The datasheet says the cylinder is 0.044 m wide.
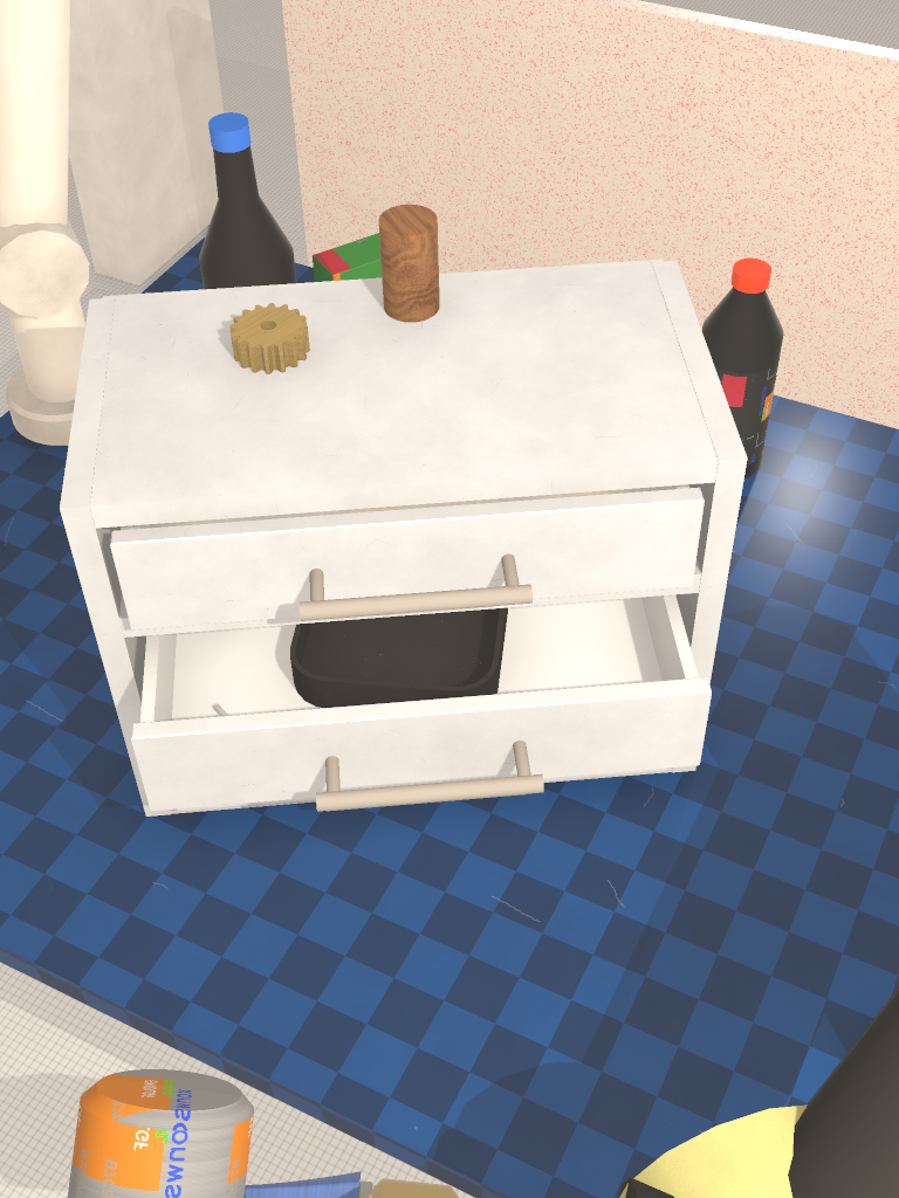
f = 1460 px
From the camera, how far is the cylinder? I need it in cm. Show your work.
True size = 4.4 cm (as stated)
Opposite edges: (381, 264), (437, 262)
Size in pixels = sqrt((437 - 381)^2 + (264 - 262)^2) = 56 px
Depth = focal length * true size / size in pixels = 1460 * 4.4 / 56 = 114.7 cm
